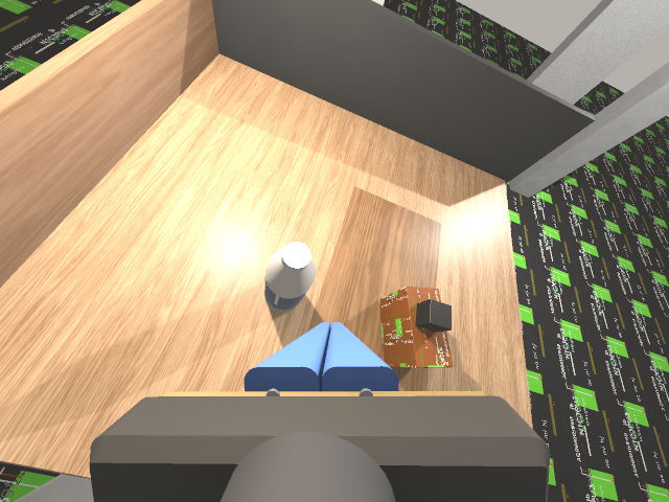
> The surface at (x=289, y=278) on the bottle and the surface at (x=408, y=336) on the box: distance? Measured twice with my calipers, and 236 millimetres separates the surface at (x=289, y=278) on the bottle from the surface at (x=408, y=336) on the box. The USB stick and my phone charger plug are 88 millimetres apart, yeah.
236 millimetres
